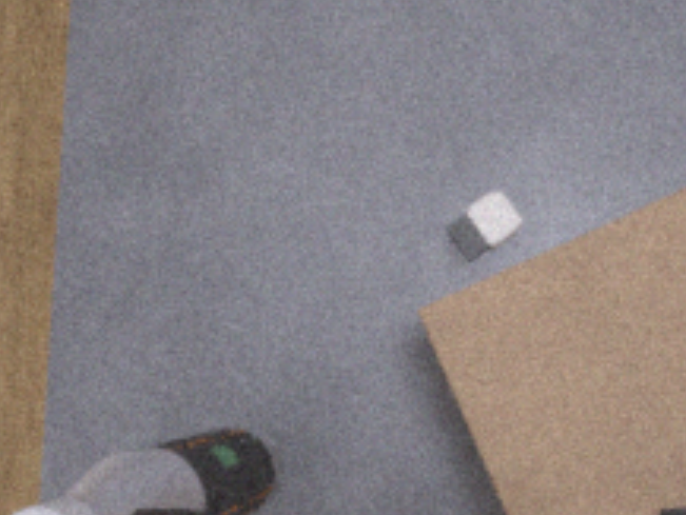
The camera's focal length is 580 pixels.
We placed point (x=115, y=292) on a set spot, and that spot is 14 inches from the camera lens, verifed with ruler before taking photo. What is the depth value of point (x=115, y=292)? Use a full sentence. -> The camera is separated from point (x=115, y=292) by 14 inches.
